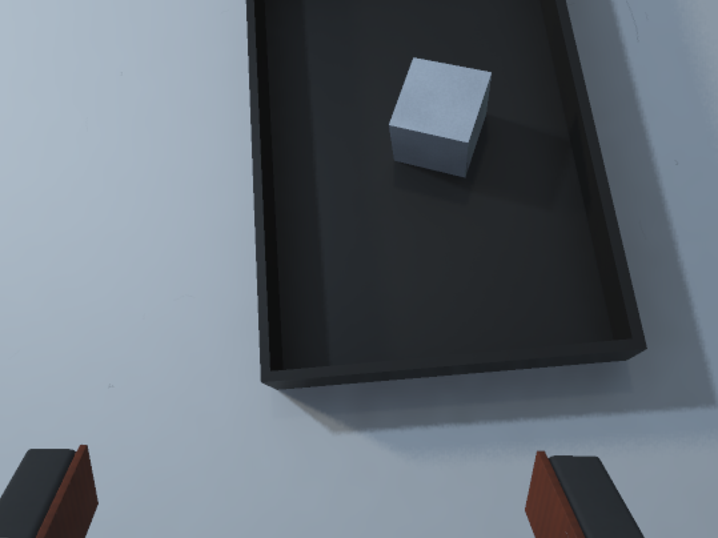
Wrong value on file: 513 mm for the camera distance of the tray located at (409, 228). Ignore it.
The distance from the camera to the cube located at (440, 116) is 239 mm.
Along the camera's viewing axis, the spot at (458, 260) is 253 mm out.
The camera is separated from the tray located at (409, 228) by 259 mm.
